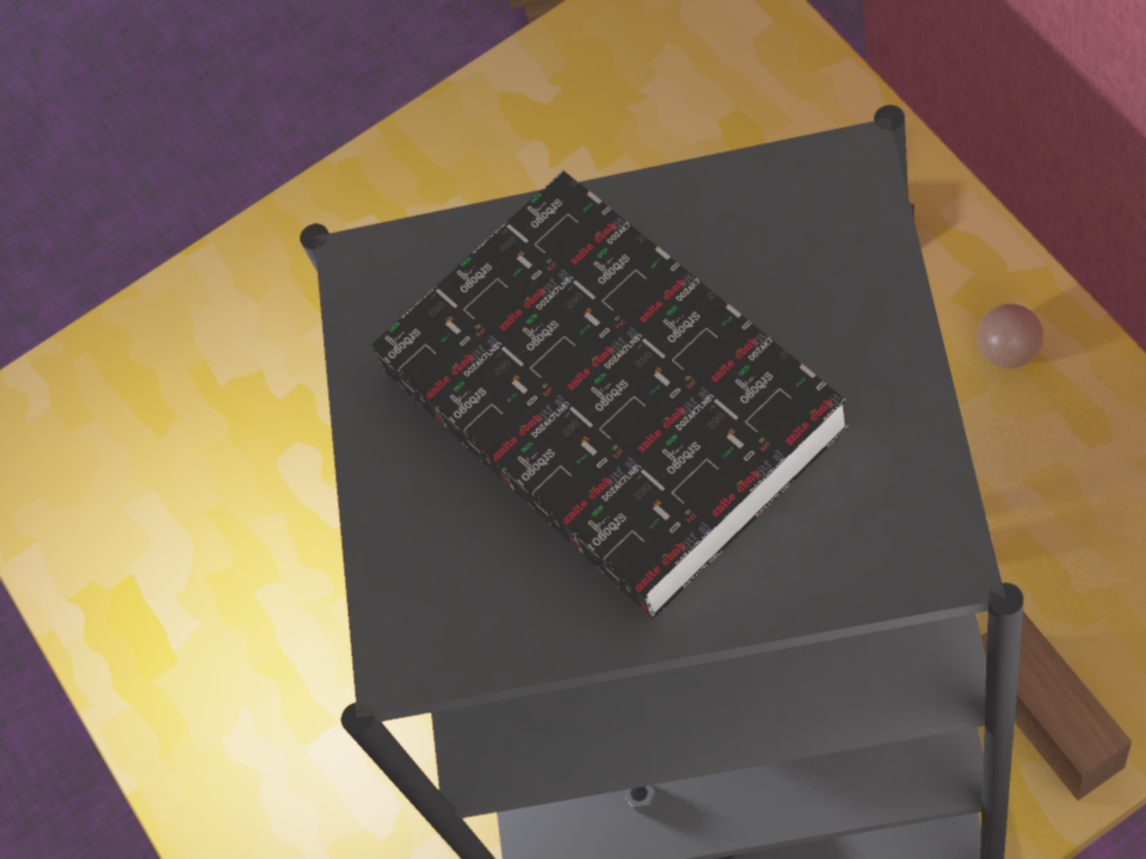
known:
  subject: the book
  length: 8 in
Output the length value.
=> Along its longest axis, the book measures 8 in.
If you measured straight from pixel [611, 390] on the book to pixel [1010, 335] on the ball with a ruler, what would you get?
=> The segment joining pixel [611, 390] on the book and pixel [1010, 335] on the ball has a length of 26 in.
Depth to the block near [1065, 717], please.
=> Along the camera's viewing axis, the block near [1065, 717] is 57 in out.
